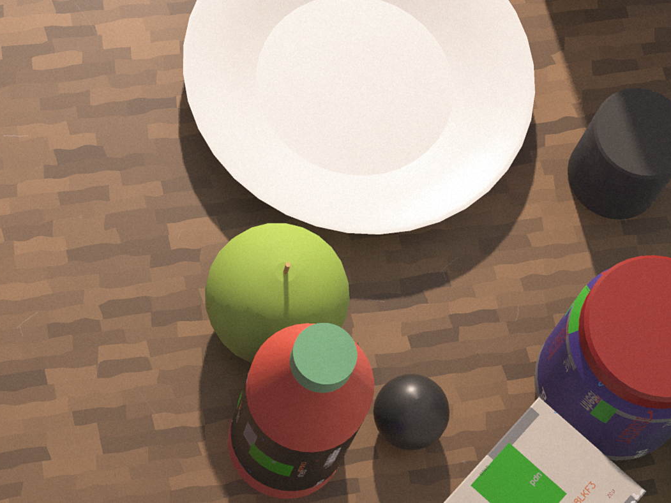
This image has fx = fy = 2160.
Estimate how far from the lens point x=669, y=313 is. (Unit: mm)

Depth: 1083 mm.

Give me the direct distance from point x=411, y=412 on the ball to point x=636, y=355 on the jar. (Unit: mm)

~120 mm

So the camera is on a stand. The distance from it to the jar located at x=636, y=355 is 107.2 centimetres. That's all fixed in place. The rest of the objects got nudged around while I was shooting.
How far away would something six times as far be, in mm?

Going by the figure you gave, it's 6432 mm.

